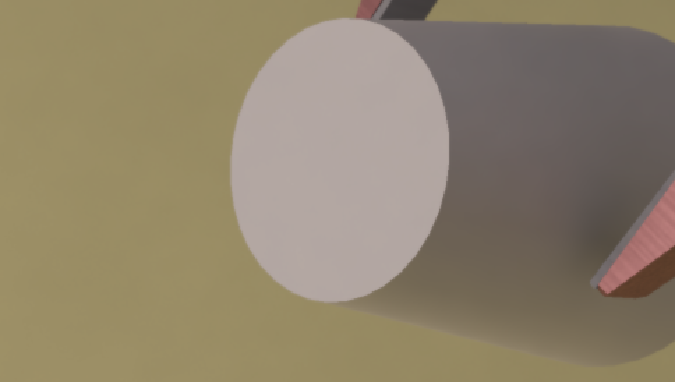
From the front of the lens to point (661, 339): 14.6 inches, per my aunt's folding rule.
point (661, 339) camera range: 14.6 inches
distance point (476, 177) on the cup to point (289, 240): 1.4 inches
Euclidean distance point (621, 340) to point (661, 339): 0.4 inches
